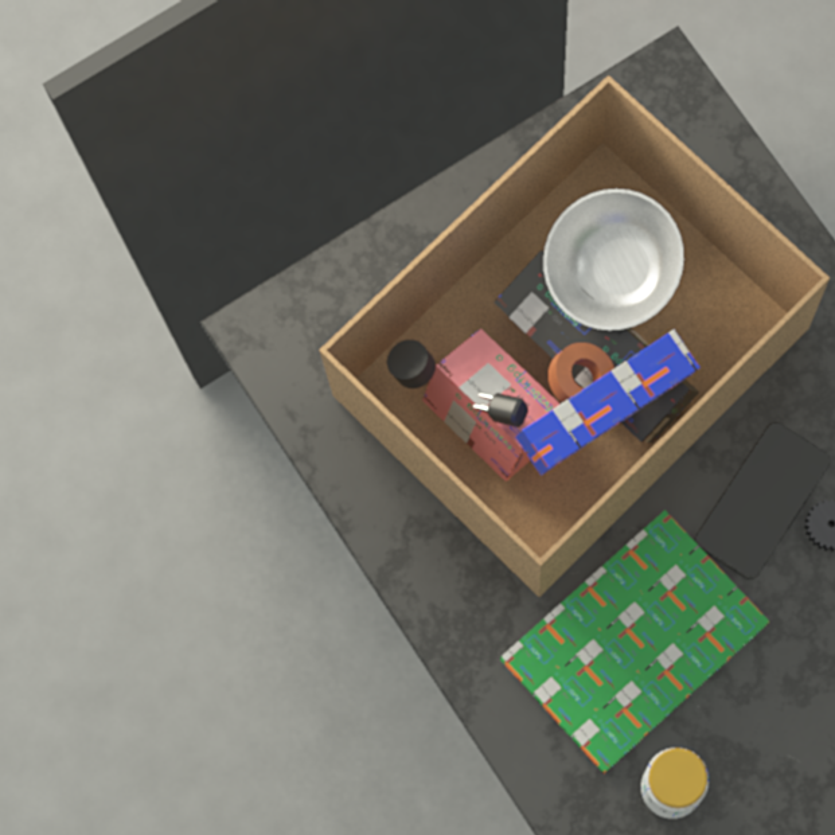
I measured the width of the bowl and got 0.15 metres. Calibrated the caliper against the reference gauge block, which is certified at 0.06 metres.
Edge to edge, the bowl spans 0.15 metres.
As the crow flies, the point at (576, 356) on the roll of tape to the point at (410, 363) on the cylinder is 0.18 metres.
